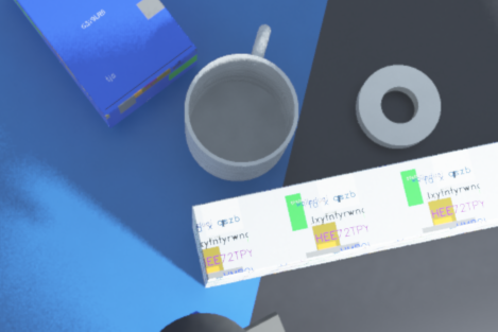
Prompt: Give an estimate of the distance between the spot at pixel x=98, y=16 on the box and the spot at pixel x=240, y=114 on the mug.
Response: About 0.151 m.

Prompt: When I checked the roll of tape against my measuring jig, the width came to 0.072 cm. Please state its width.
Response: That 0.072 cm doesn't fit this picture. I'd estimate 0.072 m.

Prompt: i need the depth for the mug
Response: That's 1.049 m.

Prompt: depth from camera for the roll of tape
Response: 1.037 m, roughly.

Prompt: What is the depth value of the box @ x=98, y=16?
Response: 1.006 m.

